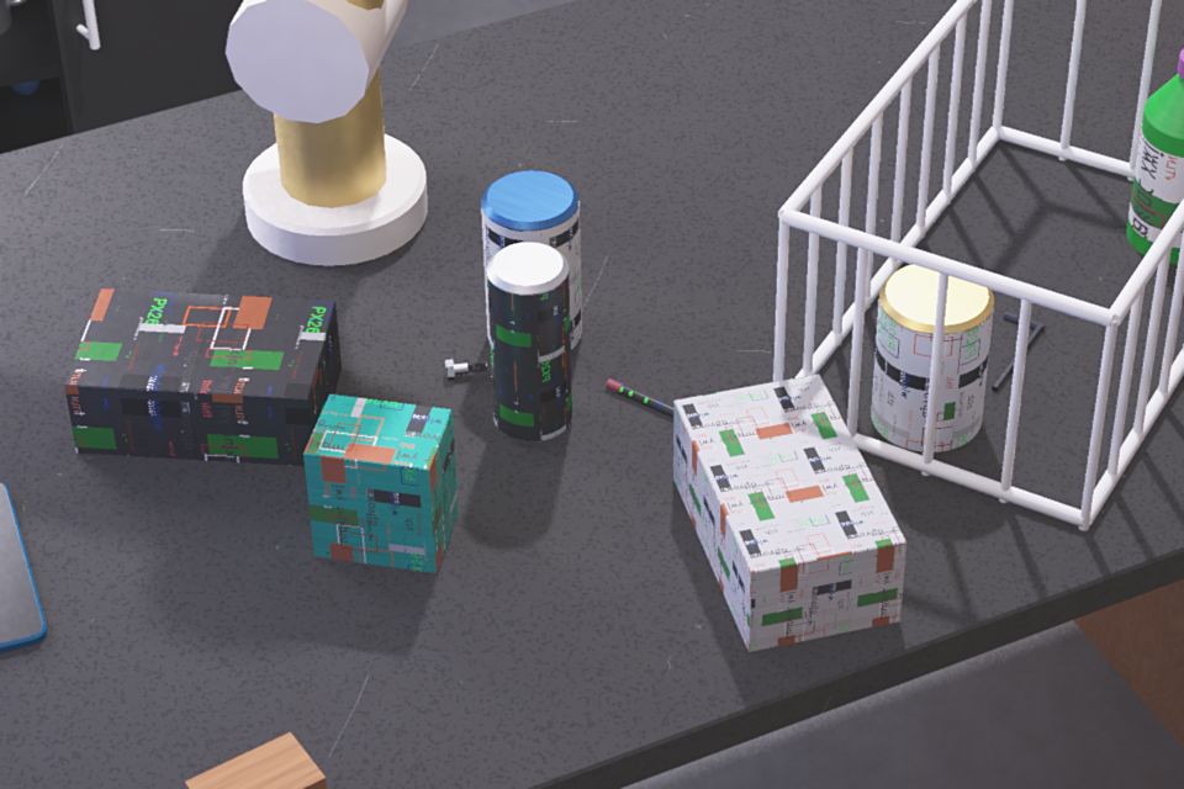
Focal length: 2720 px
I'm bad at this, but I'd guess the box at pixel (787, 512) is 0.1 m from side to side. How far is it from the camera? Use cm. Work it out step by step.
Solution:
Actual span: about 11.7 cm
Edges: (703, 547), (869, 475)
Span in the image = sqrt((869 - 703)^2 + (547 - 475)^2) = 181 px
Depth = focal length * actual span / span in the image = 2720 * 11.7 / 181 = 175.8 cm
